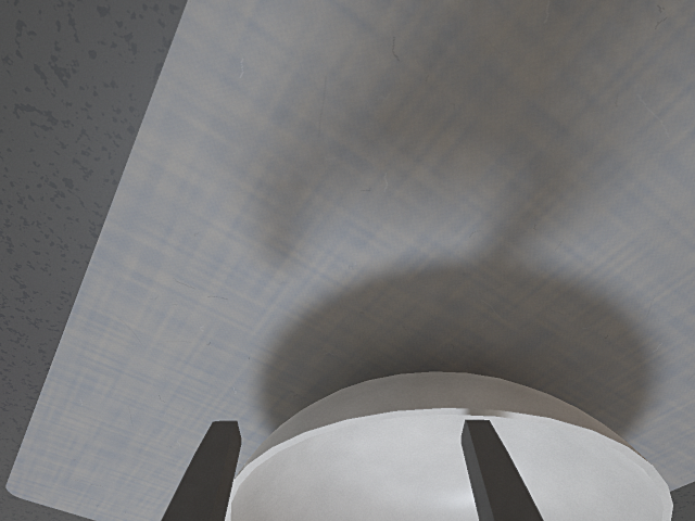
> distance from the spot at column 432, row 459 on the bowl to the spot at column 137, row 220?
It's about 175 mm.
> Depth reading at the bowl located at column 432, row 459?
211 mm from the camera.
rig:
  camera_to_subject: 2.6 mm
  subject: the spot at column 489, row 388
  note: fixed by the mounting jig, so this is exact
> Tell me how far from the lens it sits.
That 2.6 mm doesn't fit this picture. I'd estimate 132 mm.
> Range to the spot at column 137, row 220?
I'd say 142 mm.
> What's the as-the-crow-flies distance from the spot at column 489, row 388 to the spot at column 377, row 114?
Somewhere around 90 mm.
